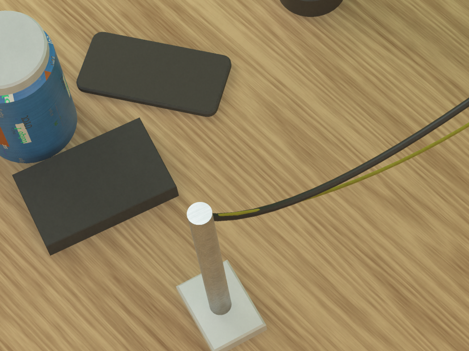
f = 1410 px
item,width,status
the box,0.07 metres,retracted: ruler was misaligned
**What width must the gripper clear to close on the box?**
Around 0.09 metres across.

